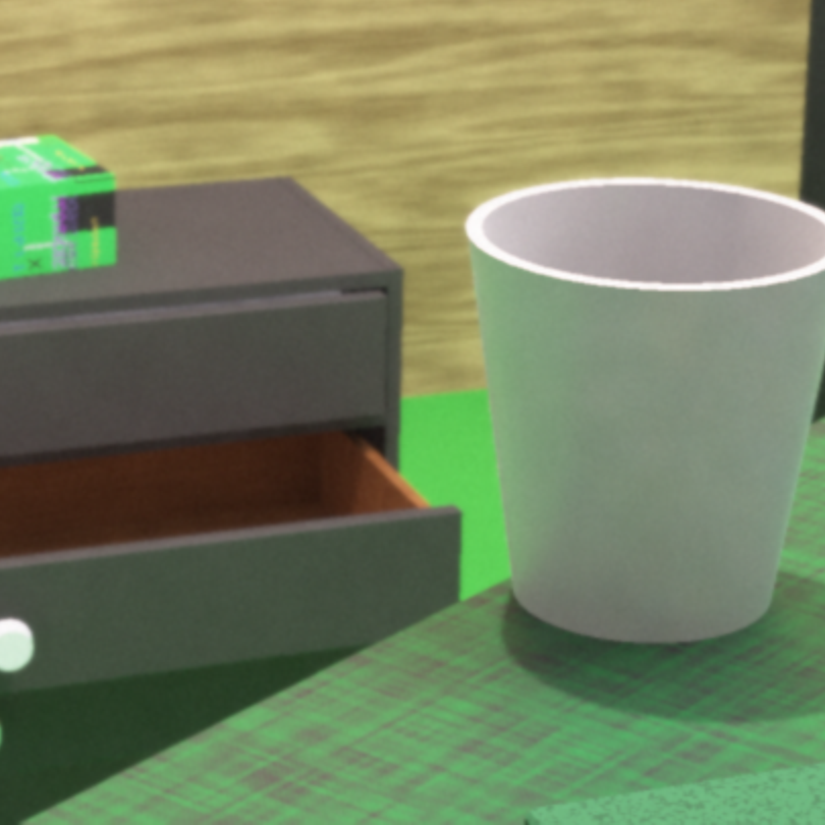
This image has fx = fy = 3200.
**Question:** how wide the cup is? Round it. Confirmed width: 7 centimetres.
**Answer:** 7 centimetres

